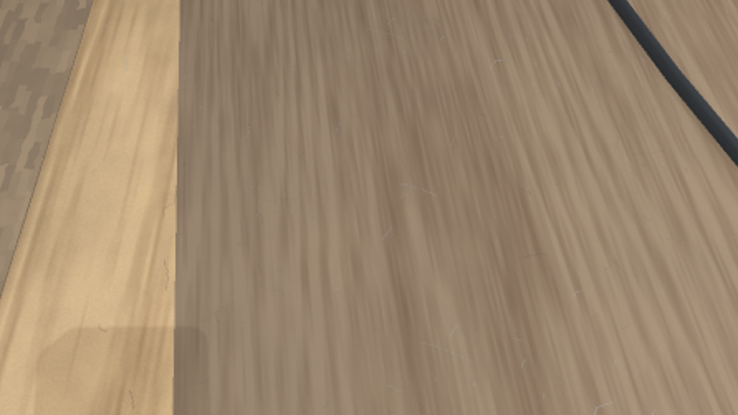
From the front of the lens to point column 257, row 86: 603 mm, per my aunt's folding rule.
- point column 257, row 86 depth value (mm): 603
